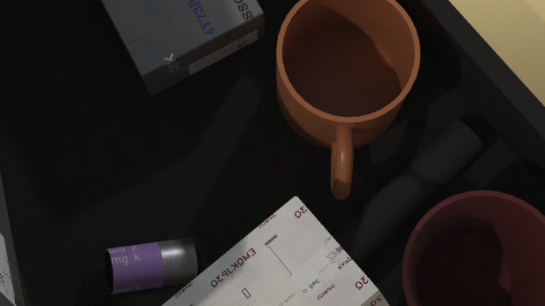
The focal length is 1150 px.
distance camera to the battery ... 66.1 cm
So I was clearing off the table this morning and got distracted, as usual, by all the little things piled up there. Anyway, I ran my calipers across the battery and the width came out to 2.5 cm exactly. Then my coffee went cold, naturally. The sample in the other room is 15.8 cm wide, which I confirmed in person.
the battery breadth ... 2.5 cm
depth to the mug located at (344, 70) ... 72.2 cm
